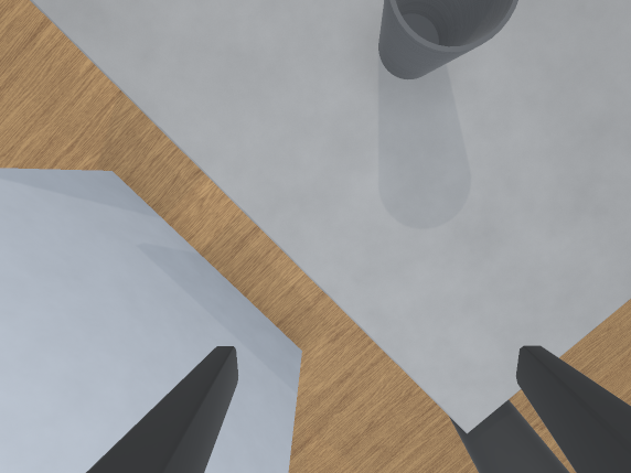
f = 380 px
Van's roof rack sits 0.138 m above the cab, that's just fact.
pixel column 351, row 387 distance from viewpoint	1.078 m.
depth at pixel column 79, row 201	0.766 m.
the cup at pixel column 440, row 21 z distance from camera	0.313 m.
